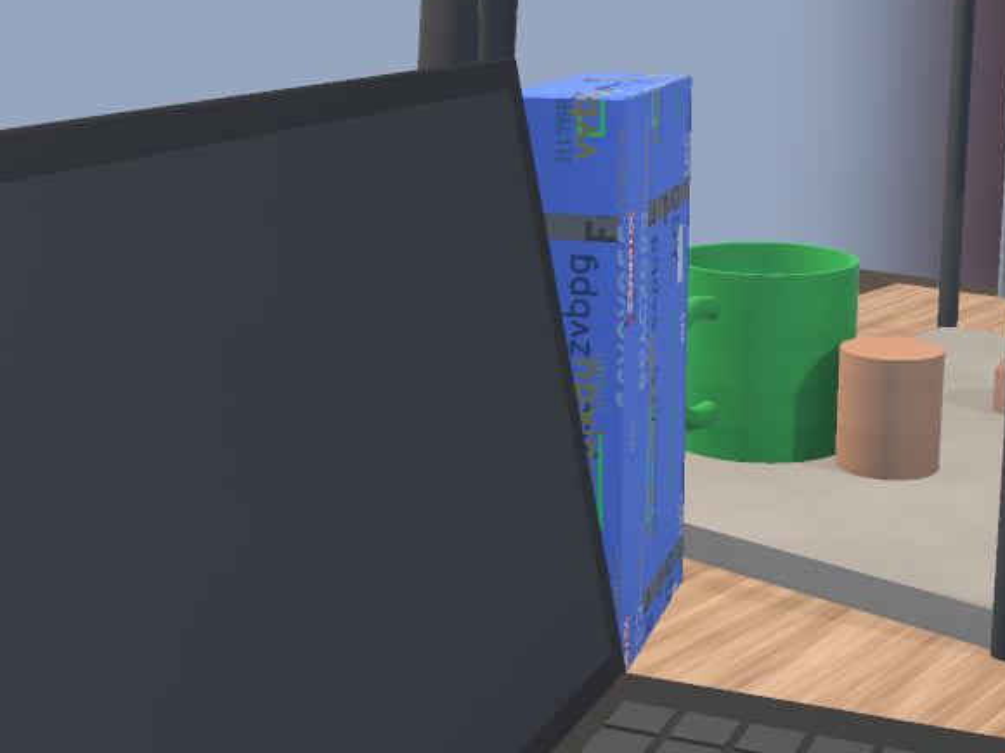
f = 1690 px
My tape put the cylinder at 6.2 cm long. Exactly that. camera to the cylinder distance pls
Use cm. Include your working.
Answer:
Physical size = 6.2 cm (your figure)
Endpoints: (887, 478), (892, 338)
Size in the image = sqrt((892 - 887)**2 + (478 - 338)**2) = 140 px
Depth = focal length * physical size / size in the image = 1690 * 6.2 / 140 = 74.8 cm
